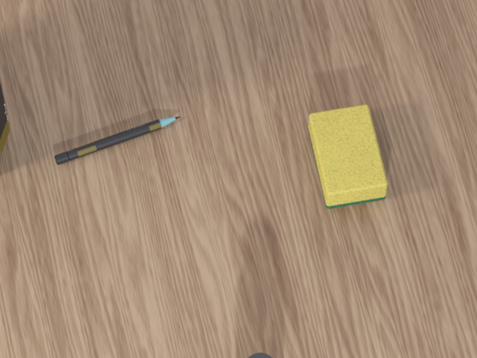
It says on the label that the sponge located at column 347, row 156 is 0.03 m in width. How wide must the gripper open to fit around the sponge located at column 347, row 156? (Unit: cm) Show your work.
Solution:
Real size ~ 3.0 cm (your figure)
Answer: 3.0 cm
